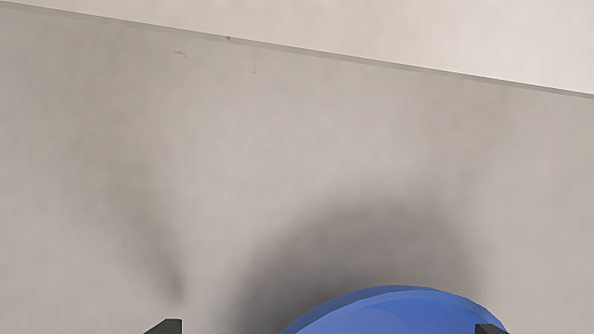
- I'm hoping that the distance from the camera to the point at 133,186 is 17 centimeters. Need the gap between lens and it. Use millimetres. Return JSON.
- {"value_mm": 133}
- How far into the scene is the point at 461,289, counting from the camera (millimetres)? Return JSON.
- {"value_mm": 182}
